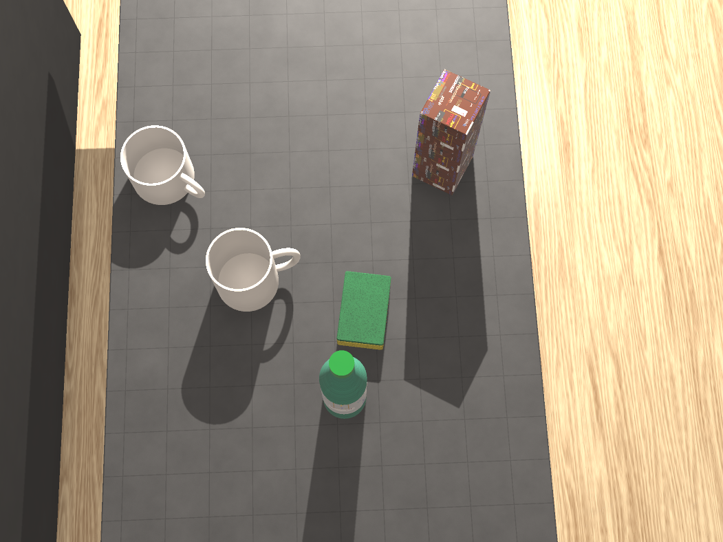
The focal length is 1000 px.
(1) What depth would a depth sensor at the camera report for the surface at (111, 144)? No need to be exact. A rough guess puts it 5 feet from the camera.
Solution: about 7 feet
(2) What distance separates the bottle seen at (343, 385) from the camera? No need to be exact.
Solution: about 4 feet
